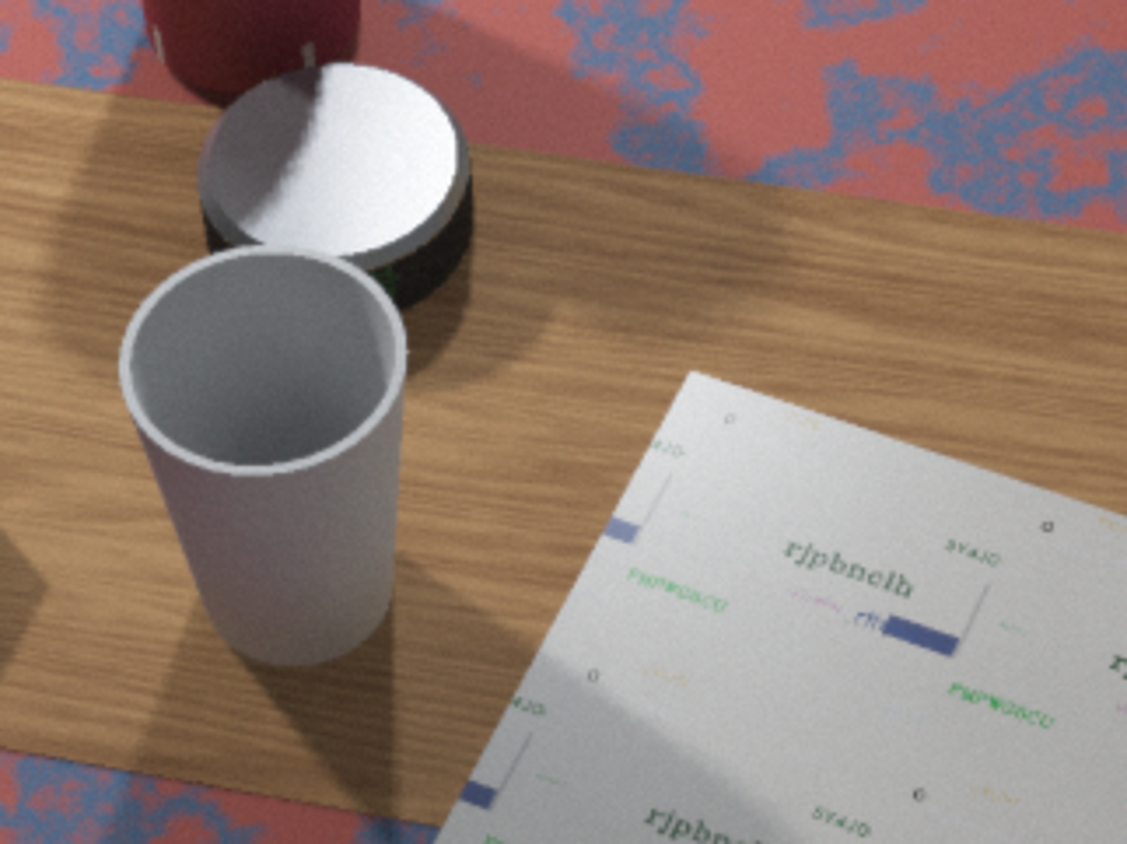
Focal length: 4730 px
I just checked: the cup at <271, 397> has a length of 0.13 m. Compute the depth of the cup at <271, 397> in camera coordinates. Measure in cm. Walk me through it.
Real span ≈ 13.0 cm (your figure)
Edges: (262, 246), (262, 660)
Span in pixels = 660 - 246 = 414 px
Distance from the camera = focal length × real span / span in pixels = 4730 × 13.0 / 414 = 148.5 cm
